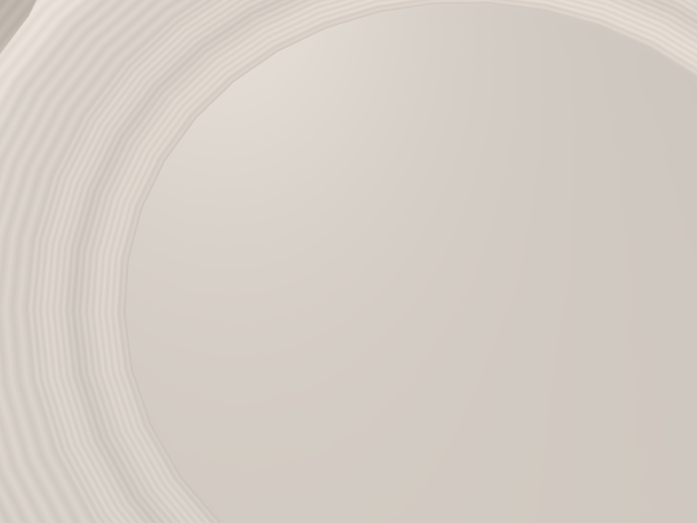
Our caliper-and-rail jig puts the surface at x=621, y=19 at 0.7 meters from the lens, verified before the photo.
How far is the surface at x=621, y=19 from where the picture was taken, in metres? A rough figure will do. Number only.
0.7

